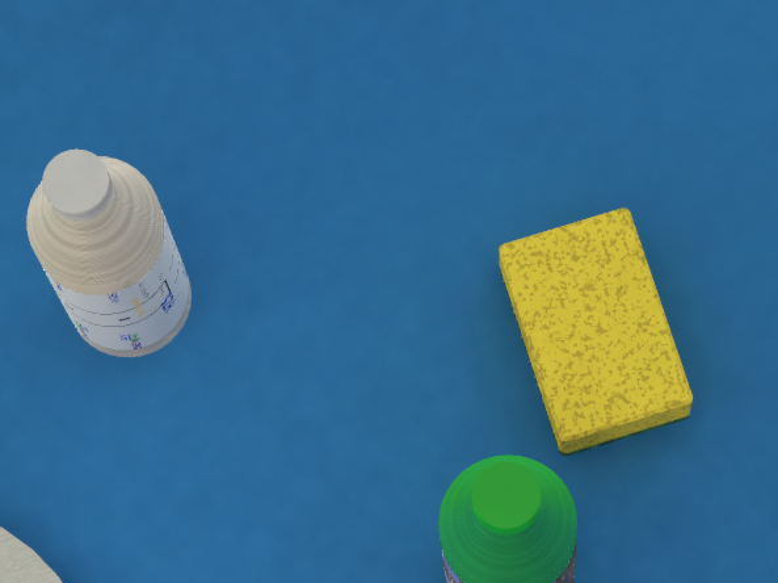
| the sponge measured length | 11 centimetres |
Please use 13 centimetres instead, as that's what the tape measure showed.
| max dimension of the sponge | 13 centimetres |
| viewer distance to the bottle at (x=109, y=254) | 172 centimetres |
